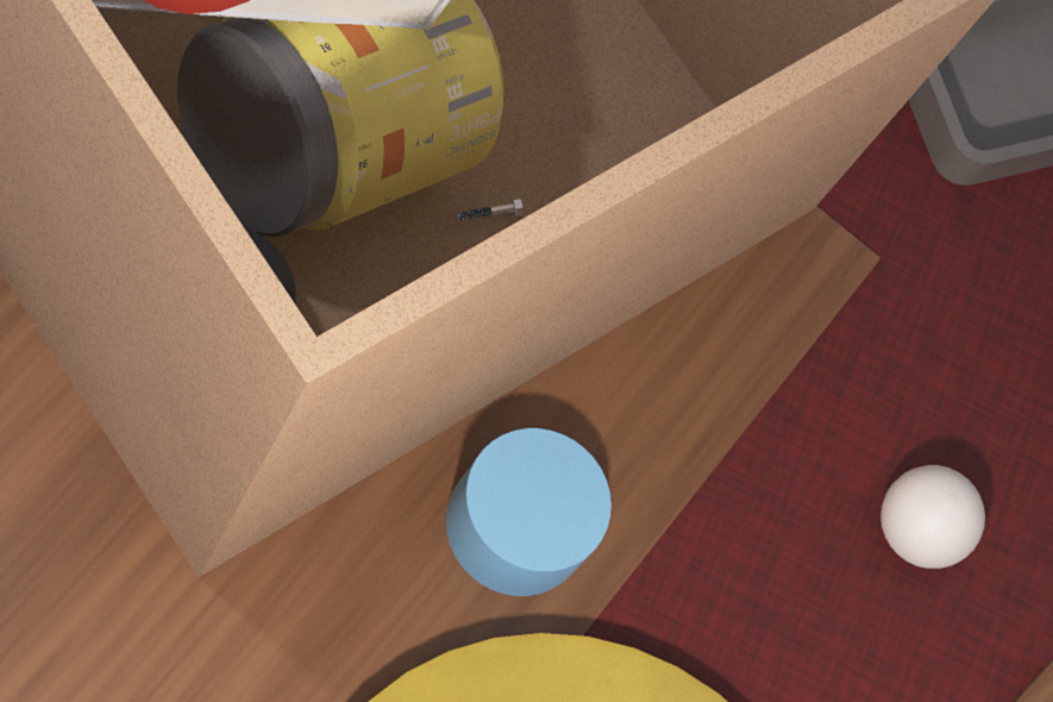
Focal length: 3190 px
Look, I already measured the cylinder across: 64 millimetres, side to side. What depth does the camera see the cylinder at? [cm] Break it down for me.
Physical span = 6.4 cm (given)
Opposite edges: (467, 572), (587, 451)
Apparent span = √((587 − 467)² + (572 − 451)²) = 170 px
Distance = focal length × physical span ÷ apparent span = 3190 × 6.4 ÷ 170 = 120.1 cm
